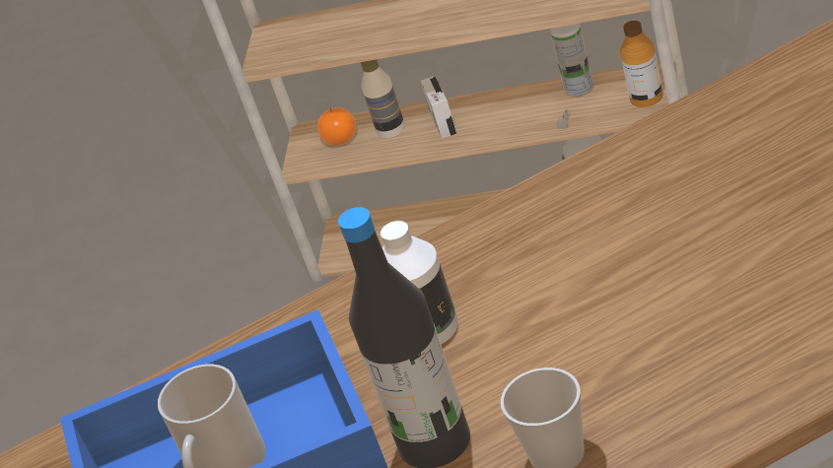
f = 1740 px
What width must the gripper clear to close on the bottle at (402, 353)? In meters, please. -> 0.08 m
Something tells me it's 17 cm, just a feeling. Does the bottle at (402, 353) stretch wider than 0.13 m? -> No
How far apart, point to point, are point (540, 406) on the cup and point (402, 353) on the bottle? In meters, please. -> 0.16 m
